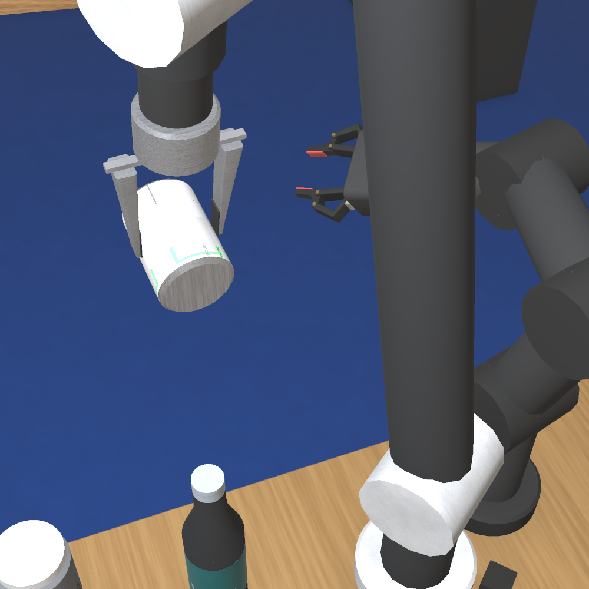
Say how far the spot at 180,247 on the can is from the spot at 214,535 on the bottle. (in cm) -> About 26.8 centimetres.
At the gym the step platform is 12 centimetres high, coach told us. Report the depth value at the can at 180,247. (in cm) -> 87.8 centimetres from the camera.
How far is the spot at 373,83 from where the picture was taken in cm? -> It's about 61.8 centimetres away.
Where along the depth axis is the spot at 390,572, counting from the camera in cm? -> I'd say 101.9 centimetres.
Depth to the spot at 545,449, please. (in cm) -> Its depth is about 117.5 centimetres.
